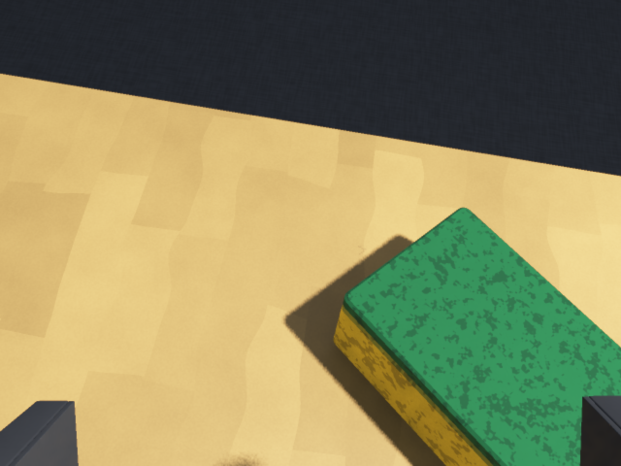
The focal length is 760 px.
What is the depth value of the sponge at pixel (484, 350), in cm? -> 23.5
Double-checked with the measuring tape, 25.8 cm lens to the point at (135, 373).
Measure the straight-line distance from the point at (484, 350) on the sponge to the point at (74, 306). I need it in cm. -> 14.2
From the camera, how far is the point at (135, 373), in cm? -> 25.8
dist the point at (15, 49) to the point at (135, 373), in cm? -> 132.6
